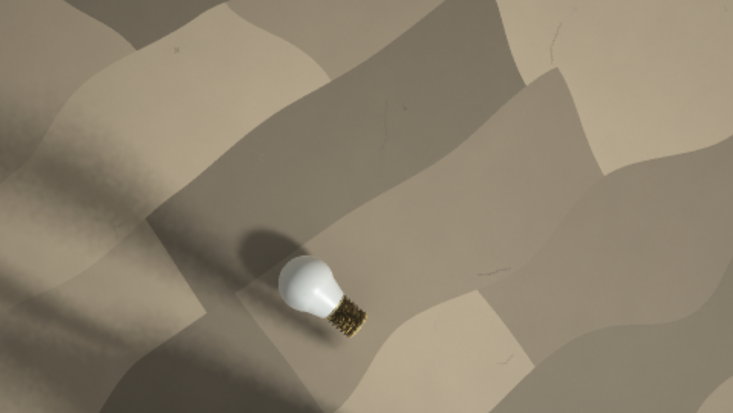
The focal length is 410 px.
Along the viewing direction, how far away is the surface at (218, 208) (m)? 0.185 m
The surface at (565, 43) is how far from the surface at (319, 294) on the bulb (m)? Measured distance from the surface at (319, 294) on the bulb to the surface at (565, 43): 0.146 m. 0.146 m
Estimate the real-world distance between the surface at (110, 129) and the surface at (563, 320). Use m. 0.213 m
